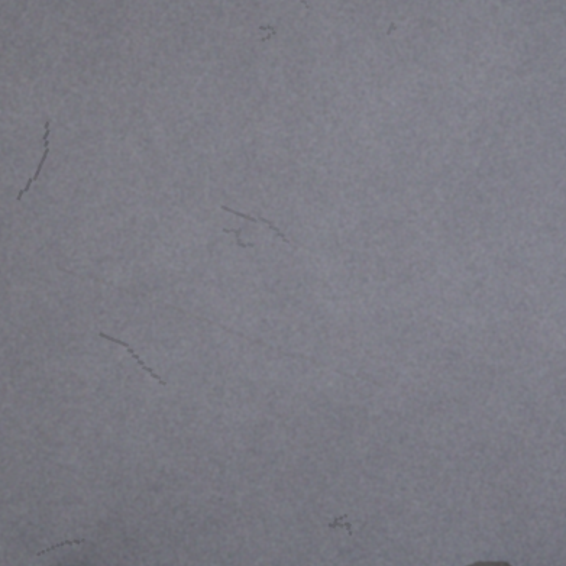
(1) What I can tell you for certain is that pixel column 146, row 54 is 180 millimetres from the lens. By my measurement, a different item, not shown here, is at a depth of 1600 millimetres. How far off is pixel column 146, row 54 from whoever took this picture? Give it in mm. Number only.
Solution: 180
